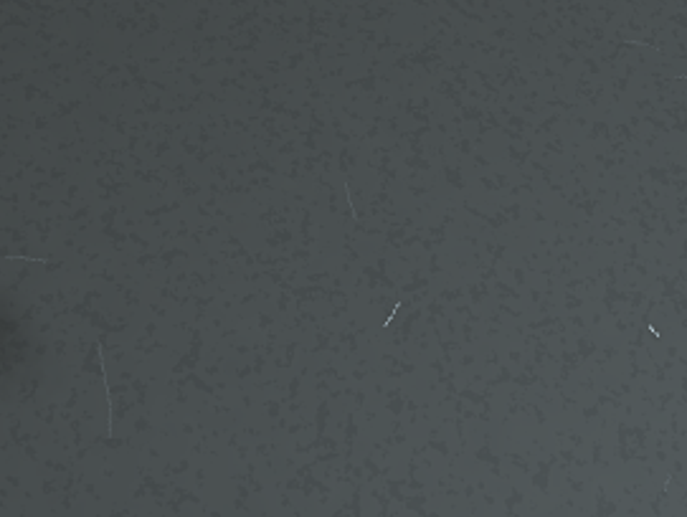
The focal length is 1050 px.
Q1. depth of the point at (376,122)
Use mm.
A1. 298

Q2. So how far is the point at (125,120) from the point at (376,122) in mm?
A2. 71

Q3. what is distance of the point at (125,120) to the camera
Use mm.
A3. 285

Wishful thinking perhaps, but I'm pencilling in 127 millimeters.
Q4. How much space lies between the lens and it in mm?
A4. 285

